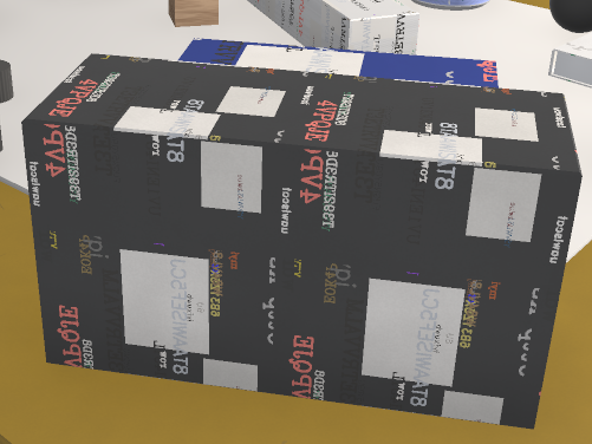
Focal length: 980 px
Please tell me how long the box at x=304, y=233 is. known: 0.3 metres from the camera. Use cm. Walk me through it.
Distance from the camera = 30.0 cm (given)
Opposite edges: (29, 190), (565, 264)
Apparent size = sqrt((565 - 29)^2 + (264 - 190)^2) = 541 px
True size = distance from the camera * apparent size / focal length = 30.0 * 541 / 980 = 16.6 cm
